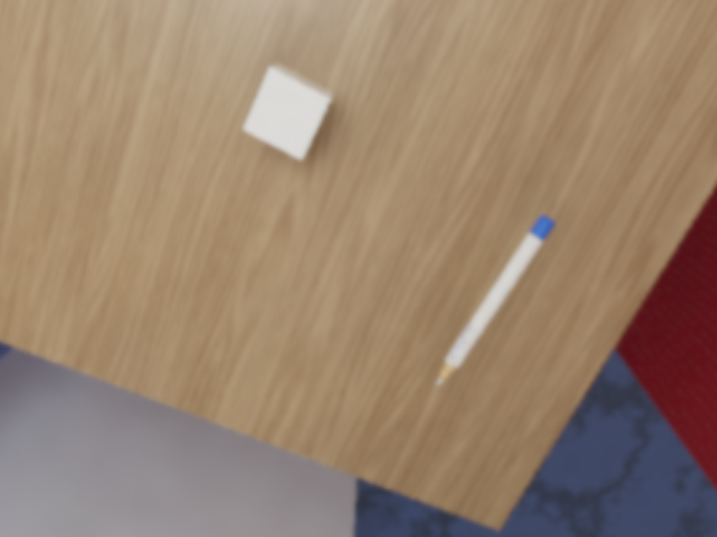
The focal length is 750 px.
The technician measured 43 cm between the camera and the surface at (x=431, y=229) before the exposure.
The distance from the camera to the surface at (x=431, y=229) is 43 cm.
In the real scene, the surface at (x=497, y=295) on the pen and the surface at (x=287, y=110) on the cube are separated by 15.5 cm, point to point.
